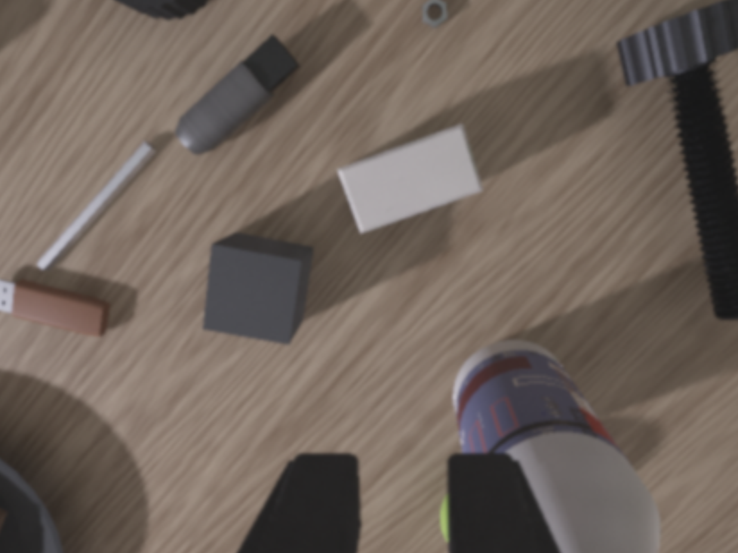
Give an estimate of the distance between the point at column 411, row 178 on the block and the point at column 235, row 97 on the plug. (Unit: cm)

about 7.8 centimeters

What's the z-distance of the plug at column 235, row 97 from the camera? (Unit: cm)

about 26.3 centimeters

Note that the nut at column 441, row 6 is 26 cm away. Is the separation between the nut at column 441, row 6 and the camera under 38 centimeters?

yes

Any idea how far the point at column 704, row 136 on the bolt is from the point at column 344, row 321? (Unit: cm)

about 16.9 centimeters

